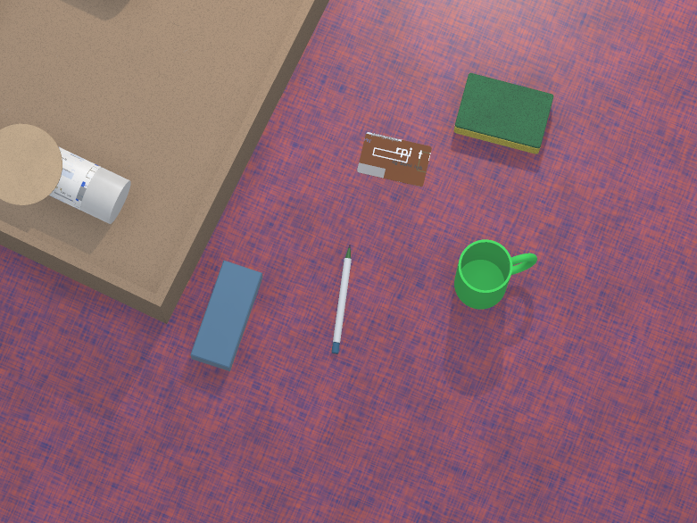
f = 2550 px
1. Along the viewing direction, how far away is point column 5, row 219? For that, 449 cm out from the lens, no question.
449 cm
